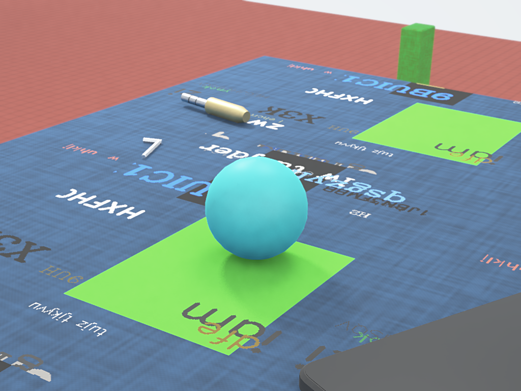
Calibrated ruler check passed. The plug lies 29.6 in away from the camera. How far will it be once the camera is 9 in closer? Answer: 20.6 in
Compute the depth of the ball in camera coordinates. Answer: roughly 19 in
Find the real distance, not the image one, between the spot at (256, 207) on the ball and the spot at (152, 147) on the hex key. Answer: roughly 8.4 in
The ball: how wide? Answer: roughly 2.2 in
